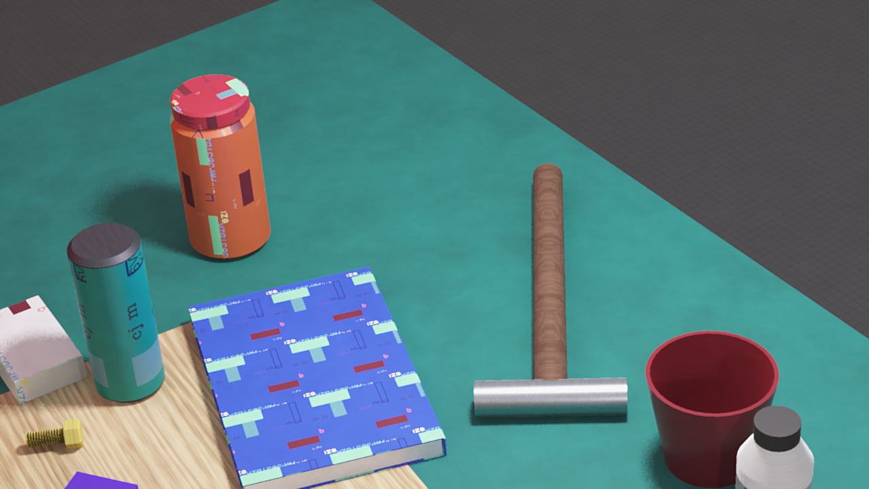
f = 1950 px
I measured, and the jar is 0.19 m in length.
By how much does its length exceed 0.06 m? 0.13 m.
